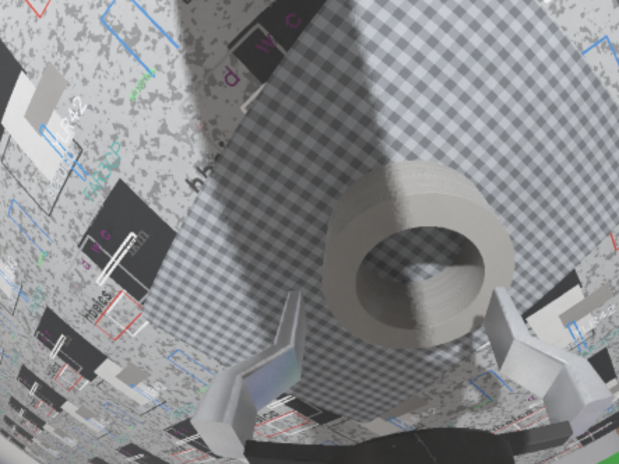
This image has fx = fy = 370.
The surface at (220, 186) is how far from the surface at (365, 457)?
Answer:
about 19.3 cm
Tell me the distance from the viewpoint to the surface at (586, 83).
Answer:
about 16.8 cm
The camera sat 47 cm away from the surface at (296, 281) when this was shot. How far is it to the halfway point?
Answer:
23.5 cm
